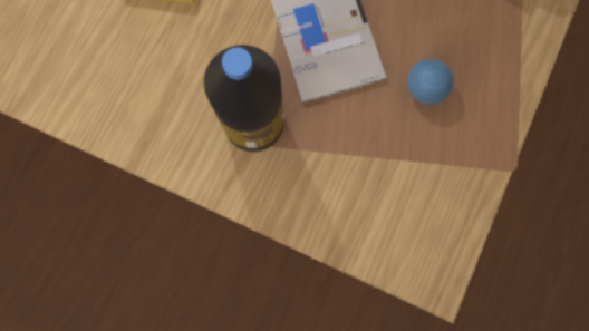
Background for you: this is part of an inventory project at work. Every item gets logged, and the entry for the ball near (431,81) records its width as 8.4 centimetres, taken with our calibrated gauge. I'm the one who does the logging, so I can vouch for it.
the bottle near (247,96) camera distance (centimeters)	97.7
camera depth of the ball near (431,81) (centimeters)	126.6
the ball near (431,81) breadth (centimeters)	8.4
